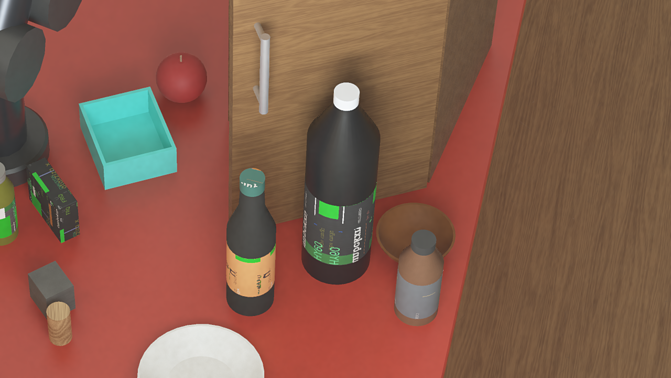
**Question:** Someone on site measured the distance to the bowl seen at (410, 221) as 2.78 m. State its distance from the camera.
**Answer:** 2.78 m

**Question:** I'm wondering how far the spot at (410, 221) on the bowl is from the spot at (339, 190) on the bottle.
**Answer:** 0.22 m

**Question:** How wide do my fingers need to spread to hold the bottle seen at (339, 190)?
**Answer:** 0.09 m

